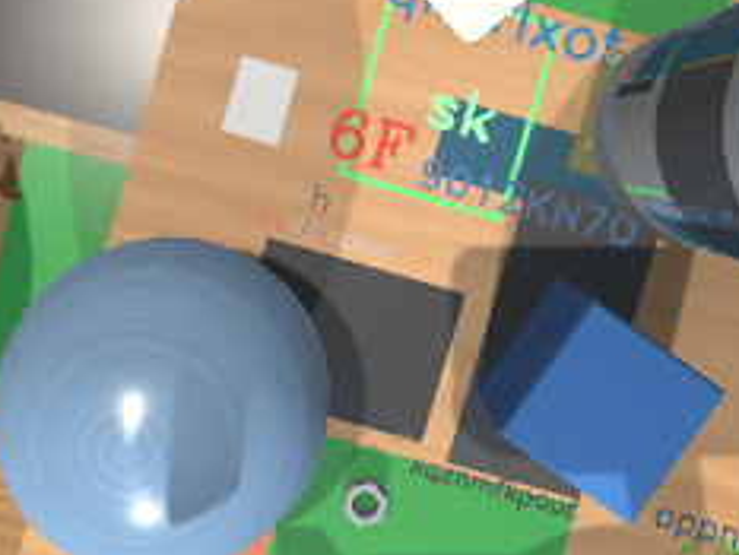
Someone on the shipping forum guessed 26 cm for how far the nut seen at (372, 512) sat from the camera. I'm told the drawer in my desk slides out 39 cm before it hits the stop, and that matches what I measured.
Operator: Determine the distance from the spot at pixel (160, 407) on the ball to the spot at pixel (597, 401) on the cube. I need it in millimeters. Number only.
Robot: 89
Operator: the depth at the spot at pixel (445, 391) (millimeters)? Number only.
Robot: 229
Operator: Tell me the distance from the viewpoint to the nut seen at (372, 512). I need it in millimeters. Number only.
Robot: 229
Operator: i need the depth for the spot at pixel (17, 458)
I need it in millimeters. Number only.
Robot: 168
